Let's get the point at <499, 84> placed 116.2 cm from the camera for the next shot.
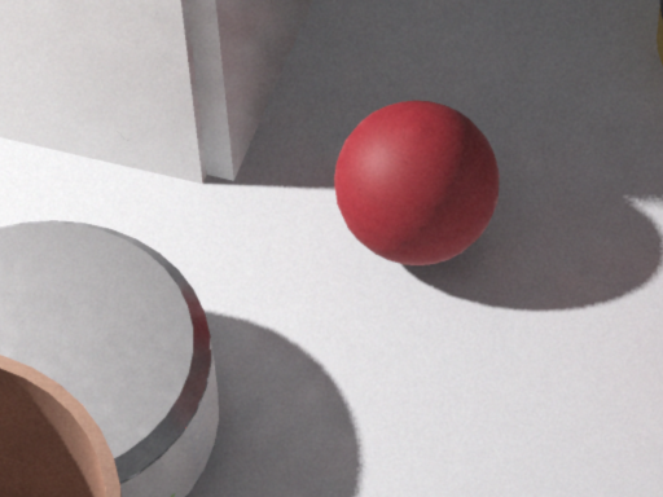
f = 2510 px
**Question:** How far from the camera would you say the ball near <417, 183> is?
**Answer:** 63.1 cm

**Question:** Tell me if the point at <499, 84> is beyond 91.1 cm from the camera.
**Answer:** no

